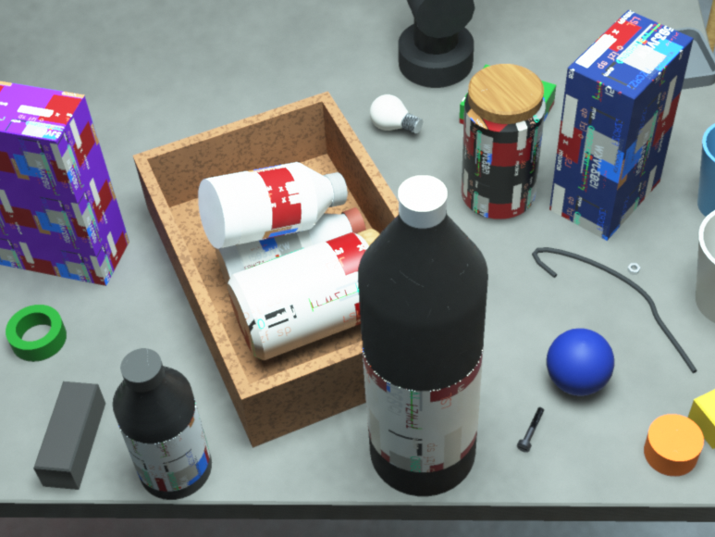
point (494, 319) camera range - 40.4 inches.
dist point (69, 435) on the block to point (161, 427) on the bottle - 4.9 inches.
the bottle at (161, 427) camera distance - 33.2 inches.
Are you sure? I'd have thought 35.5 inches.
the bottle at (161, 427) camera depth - 33.2 inches.
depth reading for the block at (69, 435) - 36.6 inches.
